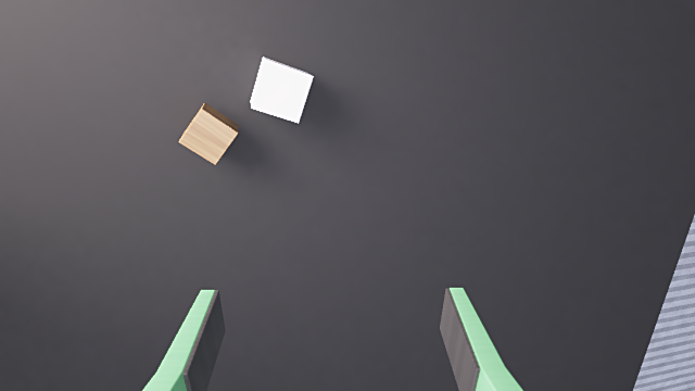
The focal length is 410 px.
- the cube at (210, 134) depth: 0.324 m.
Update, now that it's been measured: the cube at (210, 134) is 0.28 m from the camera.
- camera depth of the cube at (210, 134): 0.28 m.
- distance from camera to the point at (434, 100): 0.341 m.
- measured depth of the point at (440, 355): 0.453 m.
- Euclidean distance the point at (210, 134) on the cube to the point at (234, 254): 0.115 m.
